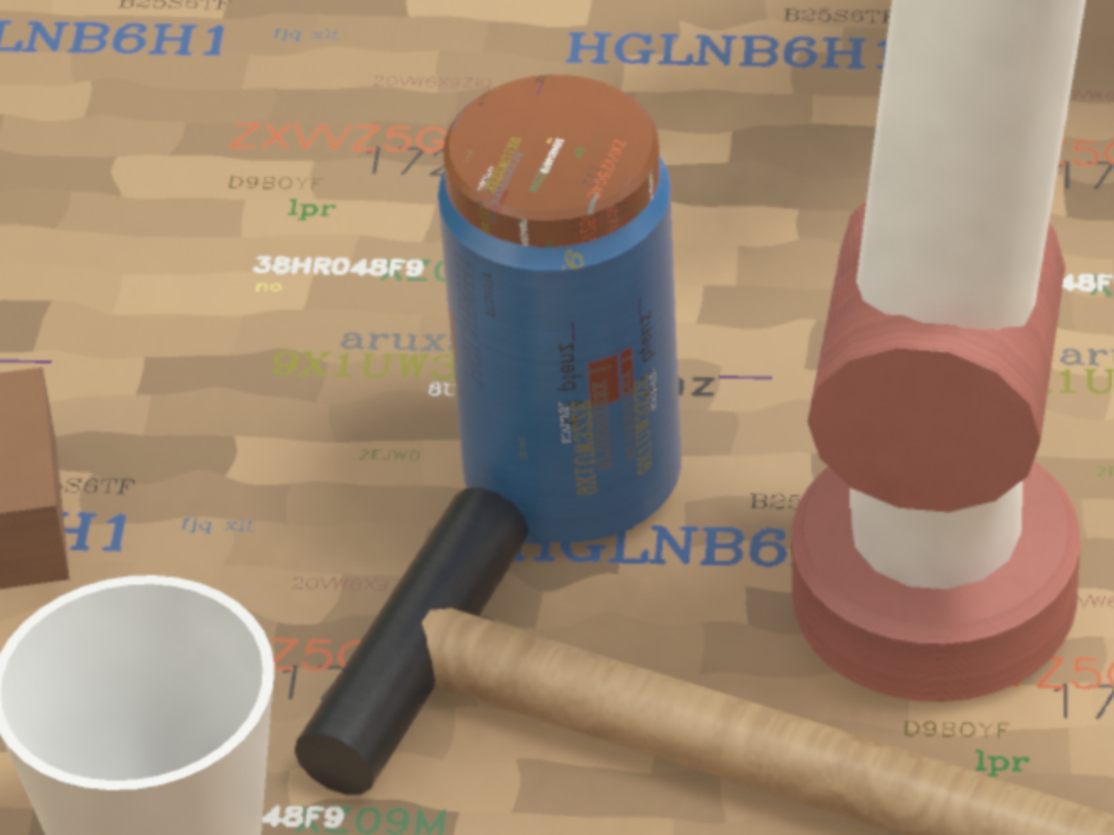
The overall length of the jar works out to 0.15 m.
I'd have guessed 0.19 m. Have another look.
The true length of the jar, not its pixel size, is 0.15 m.
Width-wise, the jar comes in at 0.07 m.
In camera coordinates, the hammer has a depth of 1.38 m.
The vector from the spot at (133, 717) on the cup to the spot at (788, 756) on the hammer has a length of 0.2 m.
